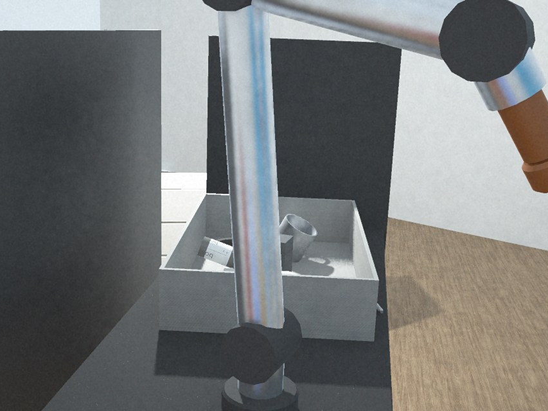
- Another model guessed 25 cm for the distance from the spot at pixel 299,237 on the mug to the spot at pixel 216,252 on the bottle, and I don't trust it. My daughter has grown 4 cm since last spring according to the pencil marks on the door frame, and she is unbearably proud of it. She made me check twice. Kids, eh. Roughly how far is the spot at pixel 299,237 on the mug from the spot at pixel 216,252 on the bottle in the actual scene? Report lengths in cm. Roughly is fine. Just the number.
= 26
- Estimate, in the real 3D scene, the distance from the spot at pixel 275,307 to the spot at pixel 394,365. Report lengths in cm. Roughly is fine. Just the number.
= 194
